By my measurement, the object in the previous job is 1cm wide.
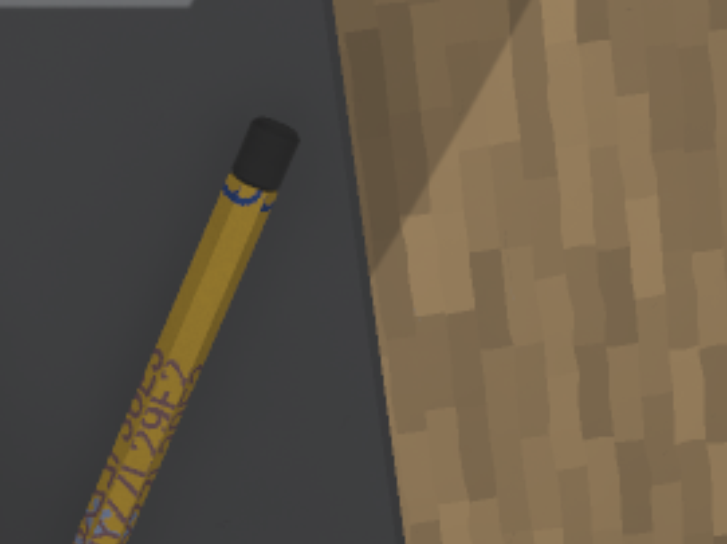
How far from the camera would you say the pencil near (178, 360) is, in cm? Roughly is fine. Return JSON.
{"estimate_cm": 26}
